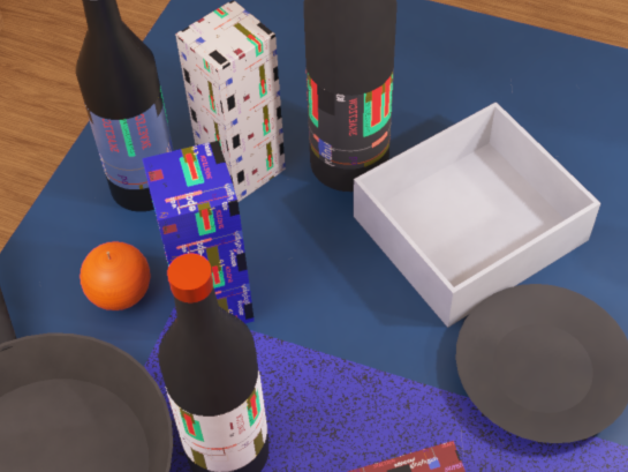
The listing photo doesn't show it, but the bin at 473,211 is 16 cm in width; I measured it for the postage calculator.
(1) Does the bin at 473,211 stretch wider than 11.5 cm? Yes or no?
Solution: Yes.
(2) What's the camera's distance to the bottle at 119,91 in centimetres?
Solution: 79.2
